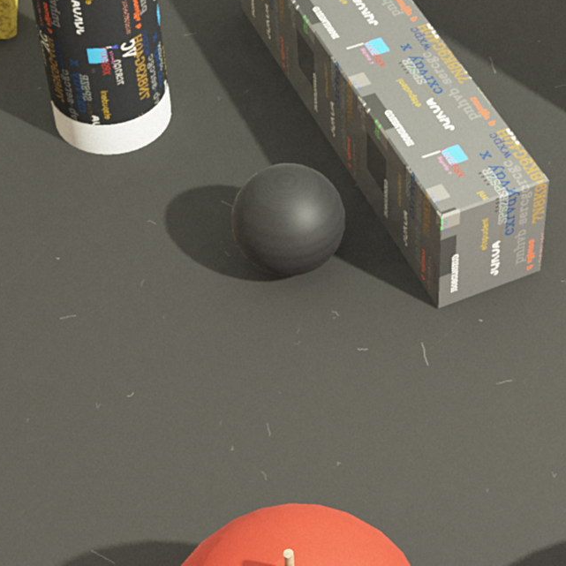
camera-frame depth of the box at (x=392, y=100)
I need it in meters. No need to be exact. 0.61 meters.
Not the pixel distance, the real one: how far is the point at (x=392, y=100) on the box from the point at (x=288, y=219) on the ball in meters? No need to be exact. 0.06 meters.
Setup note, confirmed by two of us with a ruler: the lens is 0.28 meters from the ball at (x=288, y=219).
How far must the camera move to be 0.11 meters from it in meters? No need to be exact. 0.17 meters.
